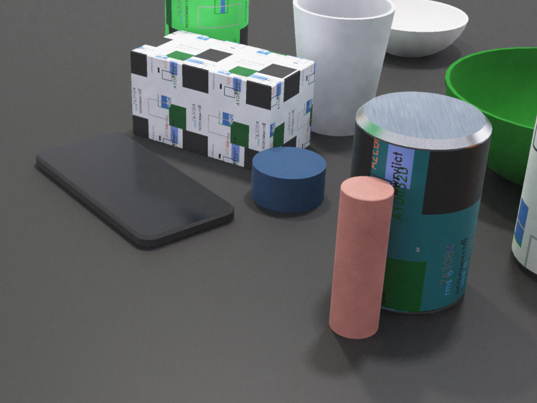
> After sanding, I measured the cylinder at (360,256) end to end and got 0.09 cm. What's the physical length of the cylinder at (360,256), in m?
It looks closer to 0.09 m, so I'd double-check that 0.09 cm.
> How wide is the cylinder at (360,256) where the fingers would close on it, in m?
0.027 m, roughly.
